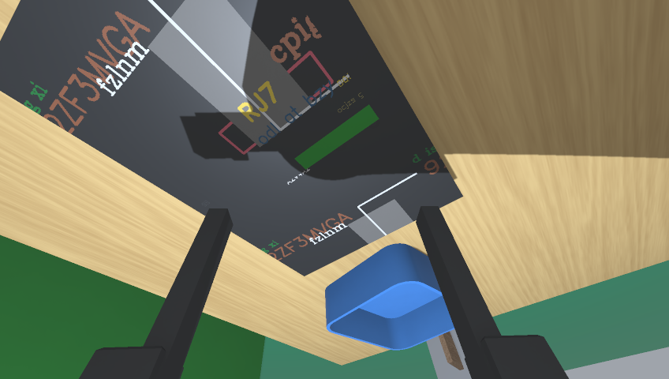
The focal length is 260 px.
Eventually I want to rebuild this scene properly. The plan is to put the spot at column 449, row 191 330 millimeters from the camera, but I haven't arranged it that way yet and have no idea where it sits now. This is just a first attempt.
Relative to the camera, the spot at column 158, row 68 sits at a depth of 132 millimeters.
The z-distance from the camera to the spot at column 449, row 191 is 200 millimeters.
